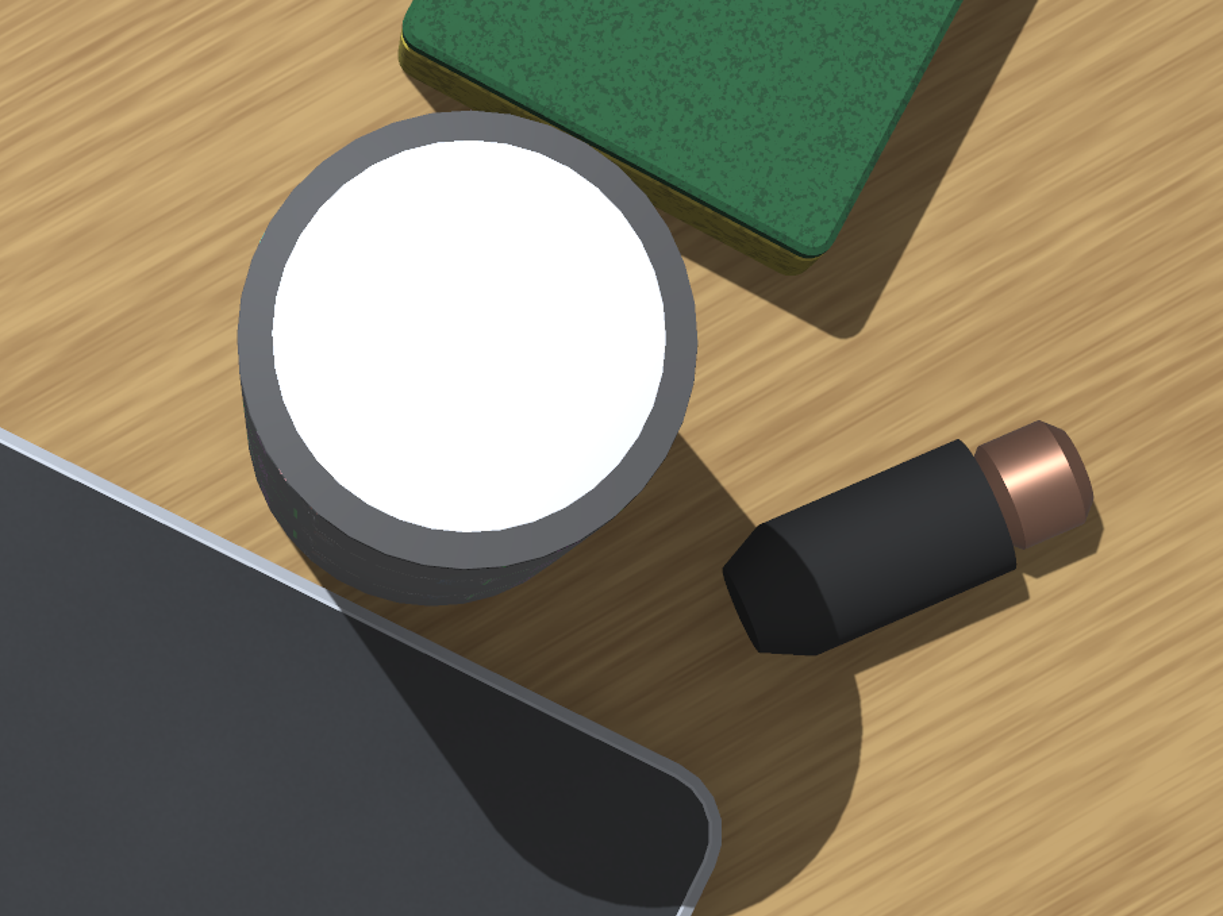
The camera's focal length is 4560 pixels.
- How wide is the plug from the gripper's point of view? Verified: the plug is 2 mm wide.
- Roughly 2cm. The 2 mm figure must have the wrong number or unit.
